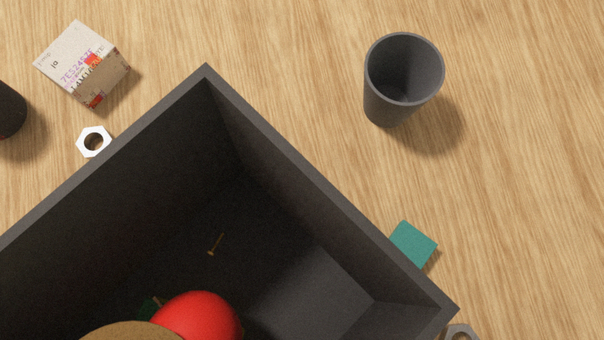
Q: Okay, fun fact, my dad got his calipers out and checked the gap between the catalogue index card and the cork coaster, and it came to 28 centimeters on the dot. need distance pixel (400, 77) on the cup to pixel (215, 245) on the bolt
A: It's about 26 centimeters.
